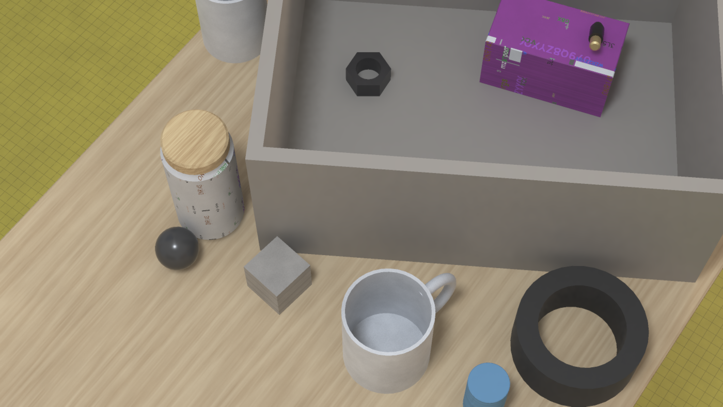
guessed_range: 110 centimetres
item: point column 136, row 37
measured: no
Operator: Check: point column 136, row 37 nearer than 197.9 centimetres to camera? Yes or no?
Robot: No
